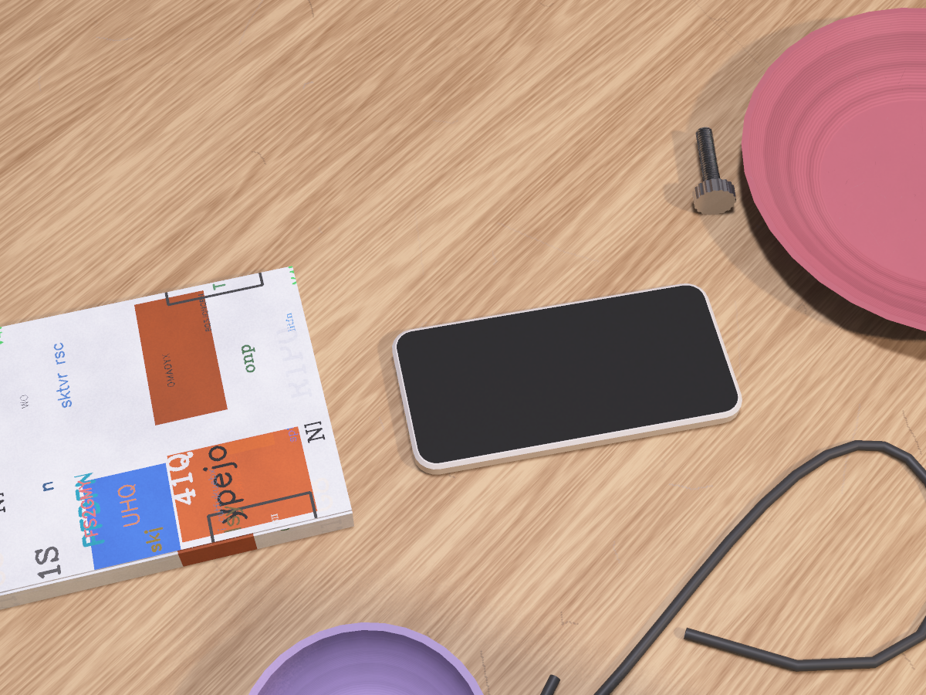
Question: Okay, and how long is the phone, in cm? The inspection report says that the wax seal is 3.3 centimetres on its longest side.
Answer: 14 centimetres

